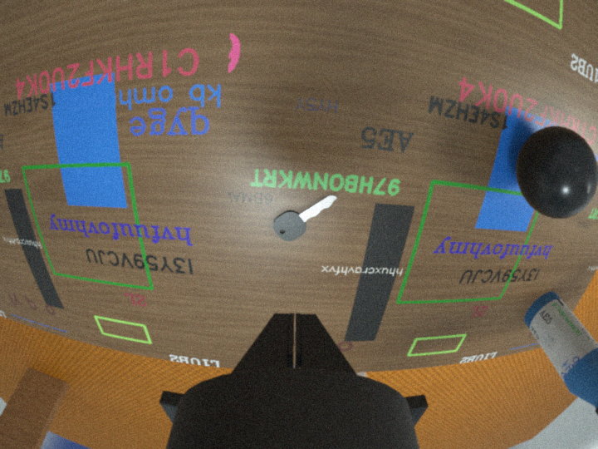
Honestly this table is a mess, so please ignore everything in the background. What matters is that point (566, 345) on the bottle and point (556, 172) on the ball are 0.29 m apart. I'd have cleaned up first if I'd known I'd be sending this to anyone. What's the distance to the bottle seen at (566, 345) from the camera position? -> Approx. 0.299 m.
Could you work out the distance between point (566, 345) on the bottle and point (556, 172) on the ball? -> 0.29 m.
